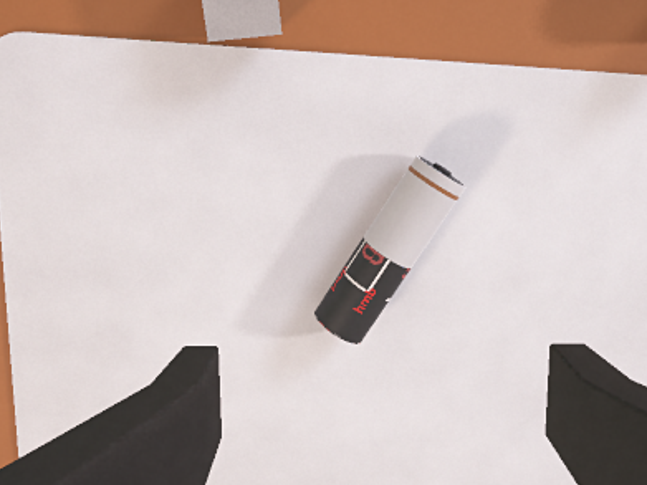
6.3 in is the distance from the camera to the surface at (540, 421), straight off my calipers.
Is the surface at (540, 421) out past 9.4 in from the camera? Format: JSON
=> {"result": false}
